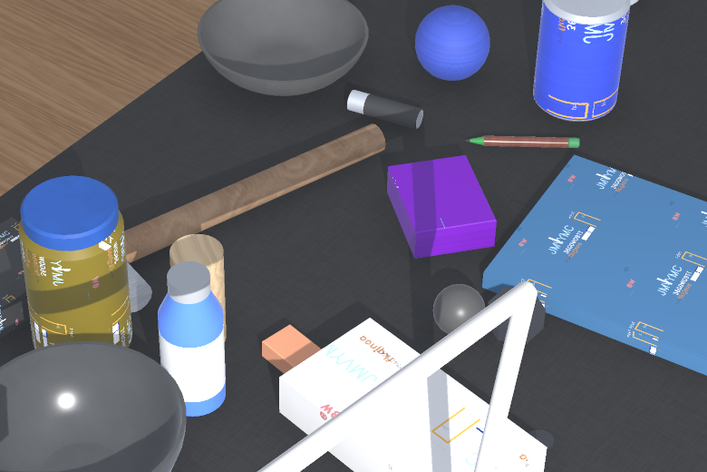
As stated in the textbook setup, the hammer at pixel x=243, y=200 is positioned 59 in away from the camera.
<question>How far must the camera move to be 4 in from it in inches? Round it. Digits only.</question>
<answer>55</answer>
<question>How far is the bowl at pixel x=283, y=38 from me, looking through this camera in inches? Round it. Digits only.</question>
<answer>67</answer>
